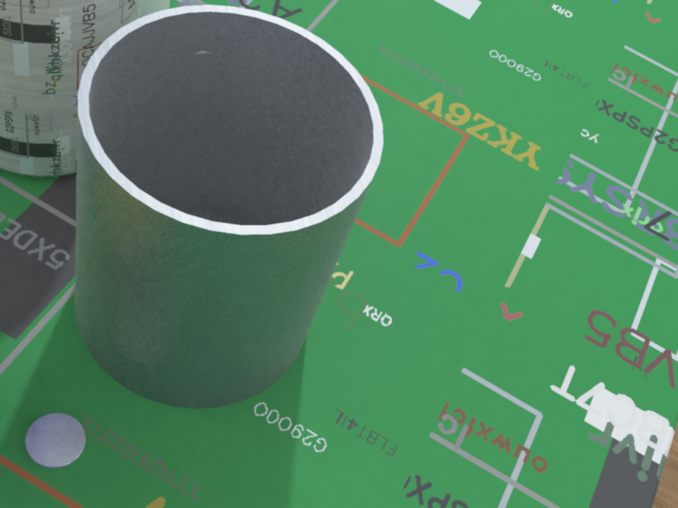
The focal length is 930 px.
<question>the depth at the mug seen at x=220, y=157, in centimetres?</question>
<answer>35.9</answer>
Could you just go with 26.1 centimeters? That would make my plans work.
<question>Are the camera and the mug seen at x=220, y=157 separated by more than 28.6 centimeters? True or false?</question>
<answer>True.</answer>
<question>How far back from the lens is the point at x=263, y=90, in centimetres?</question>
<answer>32.8</answer>
